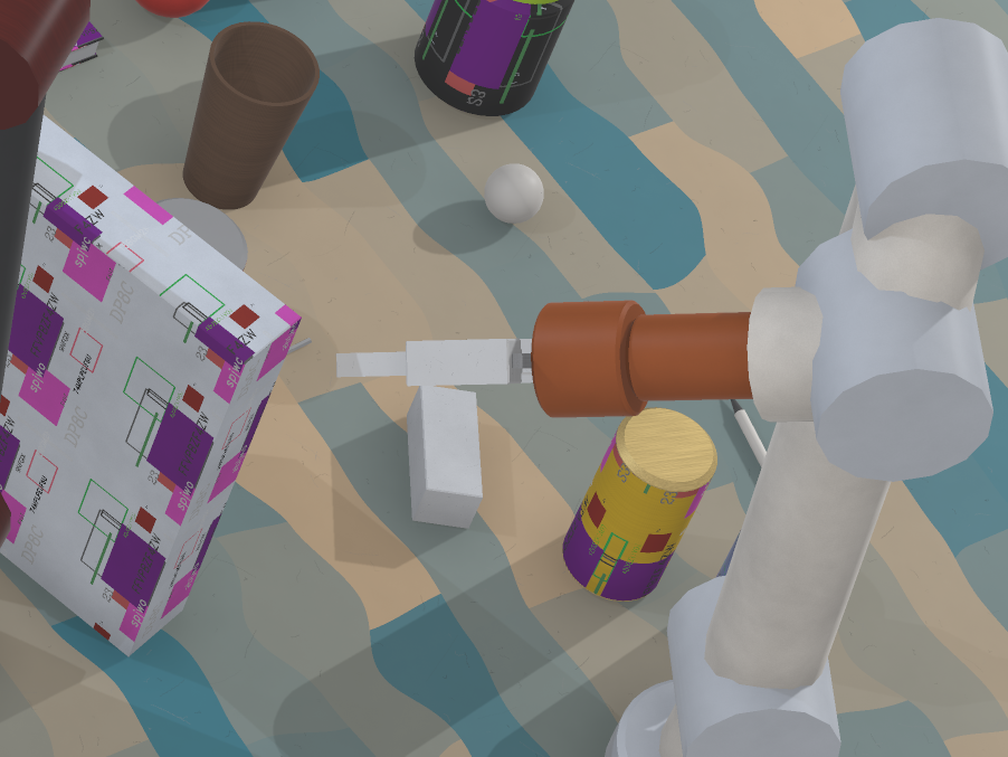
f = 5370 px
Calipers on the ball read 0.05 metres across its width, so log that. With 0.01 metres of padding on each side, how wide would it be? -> 0.07 metres
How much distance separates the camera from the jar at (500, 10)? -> 4.53 metres
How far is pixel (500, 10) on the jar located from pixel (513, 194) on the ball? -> 0.16 metres
